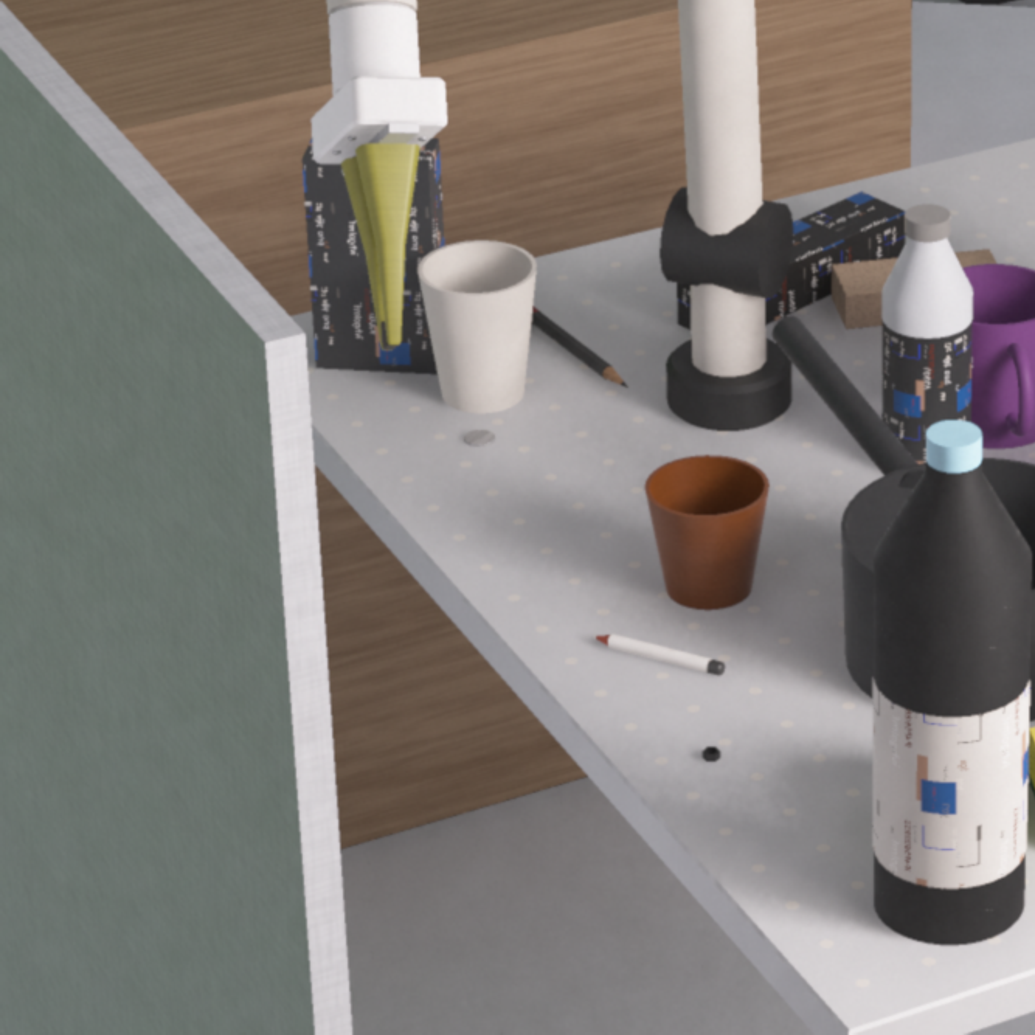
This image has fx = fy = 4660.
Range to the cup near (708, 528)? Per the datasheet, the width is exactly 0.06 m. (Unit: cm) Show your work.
Actual span = 6.0 cm (given)
Opposite edges: (654, 532), (761, 532)
Span in the image = 761 - 654 = 107 px
Distance from the camera = focal length * actual span / span in the image = 4660 * 6.0 / 107 = 261.3 cm
